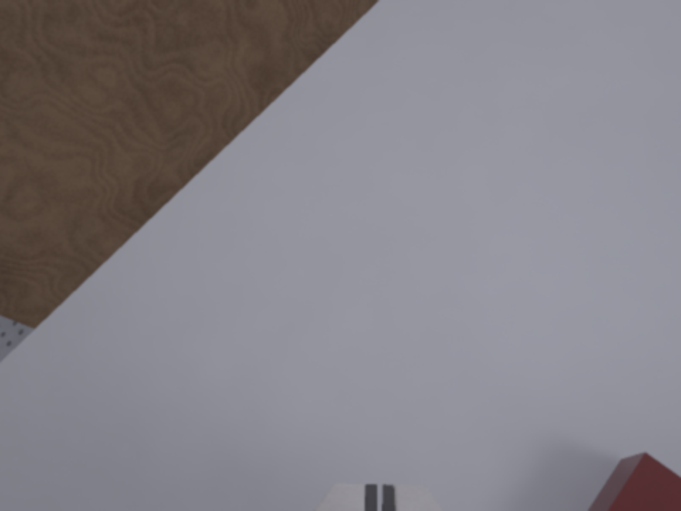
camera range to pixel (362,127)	22 cm
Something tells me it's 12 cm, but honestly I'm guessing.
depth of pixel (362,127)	22 cm
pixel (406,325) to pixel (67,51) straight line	42 cm
